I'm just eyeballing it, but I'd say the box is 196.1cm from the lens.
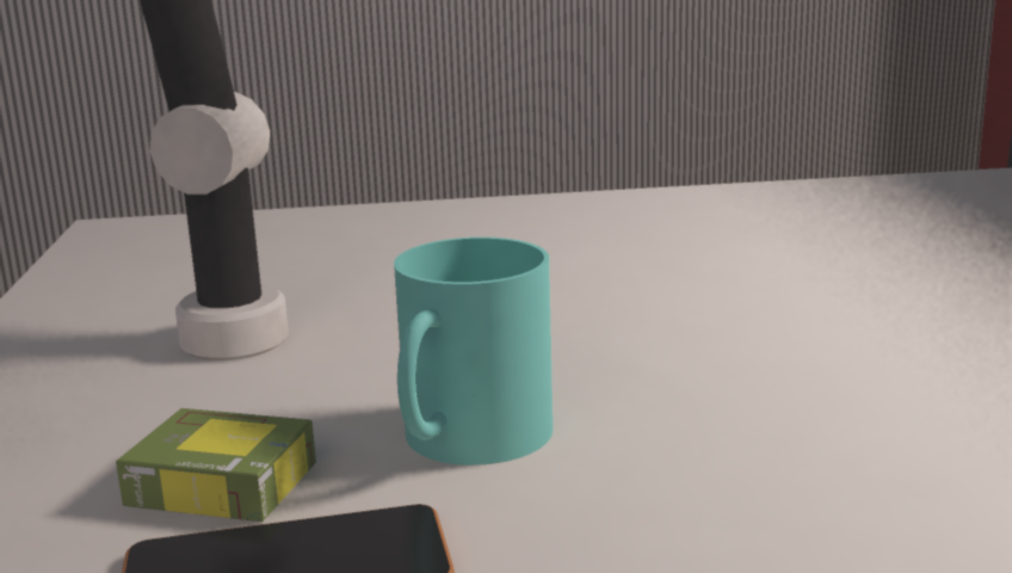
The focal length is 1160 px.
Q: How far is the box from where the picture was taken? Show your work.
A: Actual size ≈ 9.9 cm
Endpoints: (124, 455), (307, 472)
Apparent size = sqrt((307 - 124)^2 + (472 - 455)^2) = 184 px
Distance = focal length * actual size / apparent size = 1160 * 9.9 / 184 = 62.4 cm
